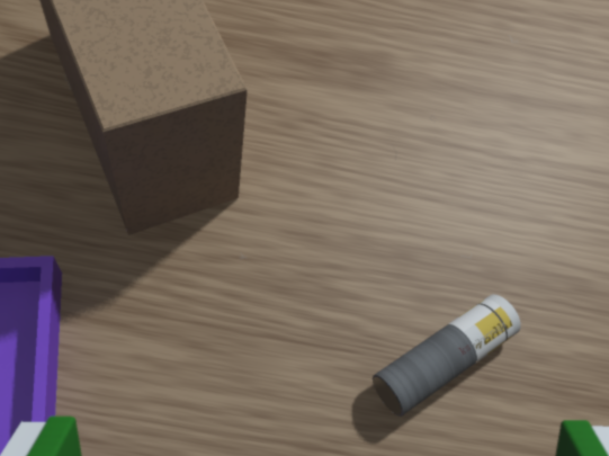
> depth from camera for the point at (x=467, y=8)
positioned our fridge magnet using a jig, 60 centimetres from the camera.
41.5 centimetres
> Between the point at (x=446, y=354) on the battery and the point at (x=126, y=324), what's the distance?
14.1 centimetres
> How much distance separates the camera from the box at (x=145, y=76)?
25.8 centimetres
